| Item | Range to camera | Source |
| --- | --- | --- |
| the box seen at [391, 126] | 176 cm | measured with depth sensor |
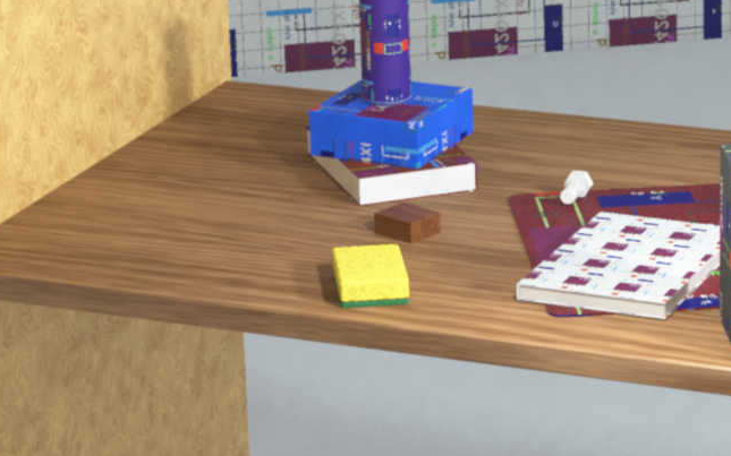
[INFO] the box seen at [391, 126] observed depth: 176 cm
